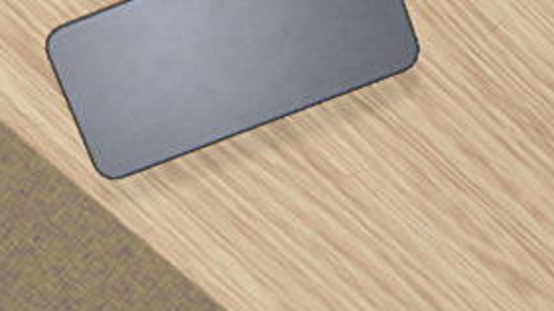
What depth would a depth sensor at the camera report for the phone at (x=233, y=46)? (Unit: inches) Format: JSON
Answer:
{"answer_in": 11.9}
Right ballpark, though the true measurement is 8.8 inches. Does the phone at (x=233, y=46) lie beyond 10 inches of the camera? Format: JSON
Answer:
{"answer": false}
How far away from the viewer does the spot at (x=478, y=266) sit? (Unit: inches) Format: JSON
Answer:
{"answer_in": 10.1}
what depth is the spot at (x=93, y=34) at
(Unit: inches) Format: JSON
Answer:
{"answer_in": 8.5}
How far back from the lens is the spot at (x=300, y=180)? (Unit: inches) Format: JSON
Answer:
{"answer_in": 9.6}
